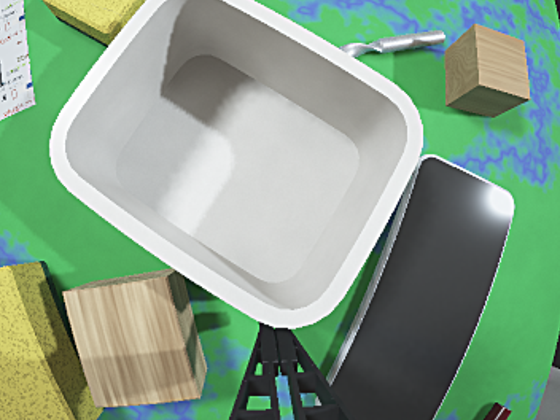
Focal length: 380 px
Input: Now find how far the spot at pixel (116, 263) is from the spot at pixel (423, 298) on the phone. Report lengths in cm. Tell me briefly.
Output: Looks like 16.7 centimetres.
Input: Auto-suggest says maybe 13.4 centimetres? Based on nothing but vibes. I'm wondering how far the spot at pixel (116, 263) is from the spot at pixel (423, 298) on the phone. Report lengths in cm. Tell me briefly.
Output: I get 16.7 centimetres.
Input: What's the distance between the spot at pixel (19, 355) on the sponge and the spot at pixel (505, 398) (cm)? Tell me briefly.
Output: Somewhere around 29 centimetres.
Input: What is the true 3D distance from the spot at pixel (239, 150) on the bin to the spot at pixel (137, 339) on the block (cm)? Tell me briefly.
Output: They're about 10.7 centimetres apart.
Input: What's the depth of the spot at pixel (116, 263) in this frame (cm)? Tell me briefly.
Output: It's about 18.8 centimetres away.
